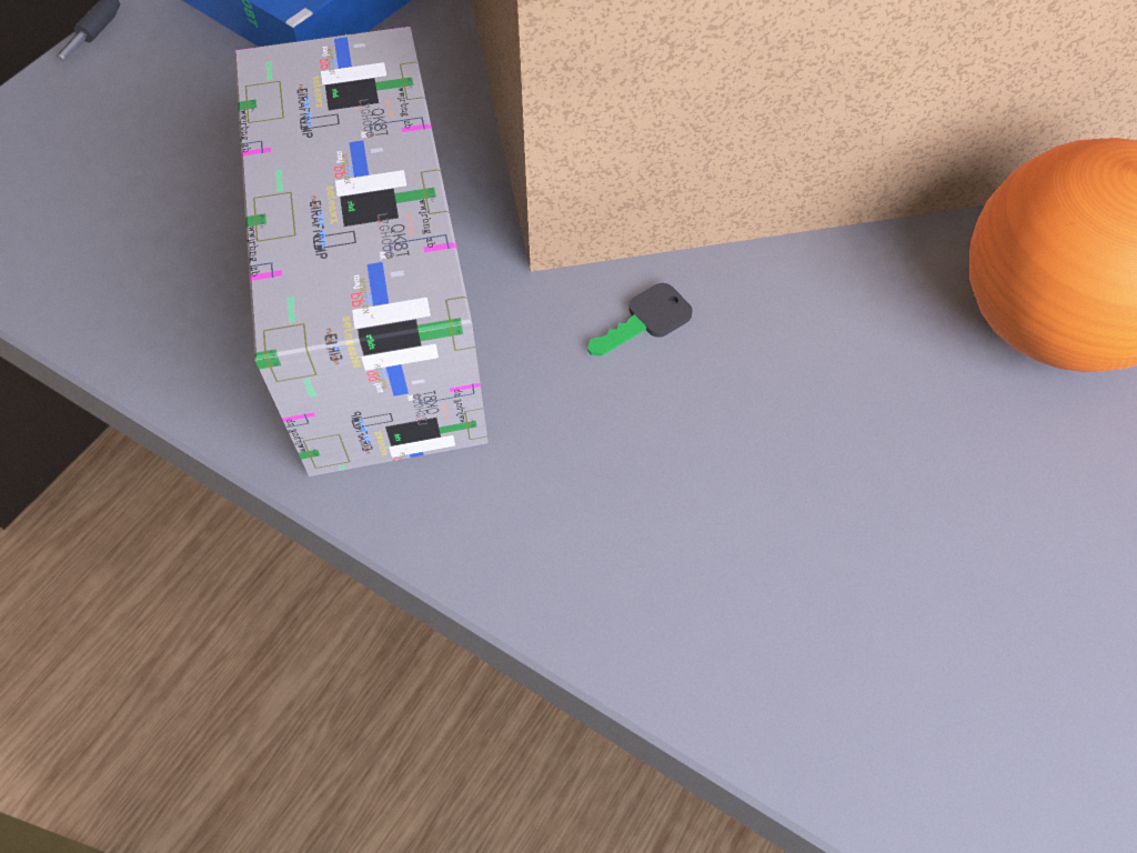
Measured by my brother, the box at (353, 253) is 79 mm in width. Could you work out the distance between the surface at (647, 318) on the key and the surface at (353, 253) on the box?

~154 mm

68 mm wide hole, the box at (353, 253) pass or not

no

